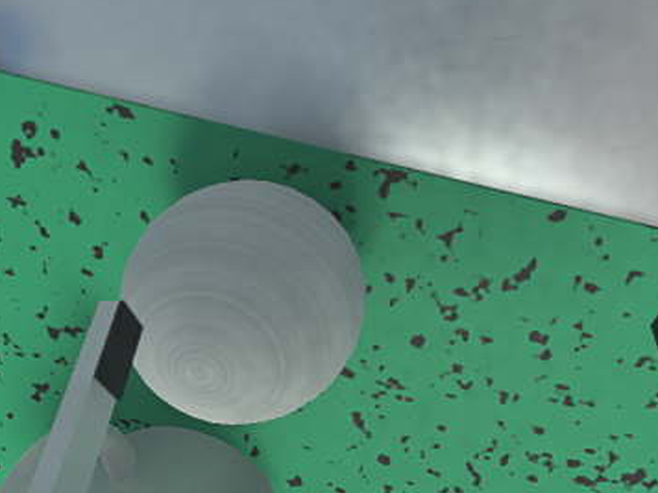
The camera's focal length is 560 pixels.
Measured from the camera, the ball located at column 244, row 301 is 131 mm away.
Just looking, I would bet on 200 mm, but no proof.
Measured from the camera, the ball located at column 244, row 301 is 131 mm away.
